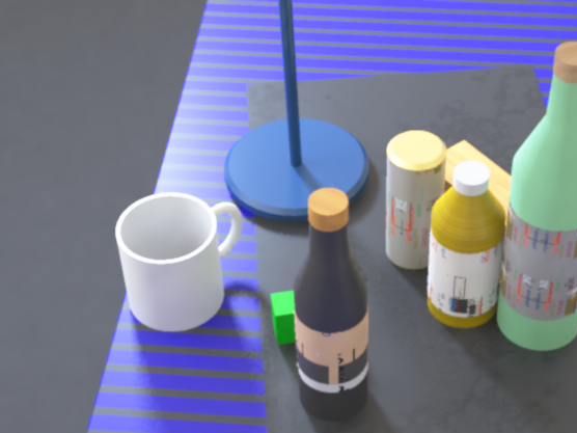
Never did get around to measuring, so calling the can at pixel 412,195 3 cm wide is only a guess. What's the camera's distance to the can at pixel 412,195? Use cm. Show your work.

Physical size ≈ 4.7 cm
Edge pixels: (386, 199), (437, 200)
Apparent size = sqrt((437 - 386)^2 + (200 - 199)^2) = 51 px
Focal length ≈ 1320 px
Depth = focal length * physical size / apparent size = 1320 * 4.7 / 51 = 121.6 cm
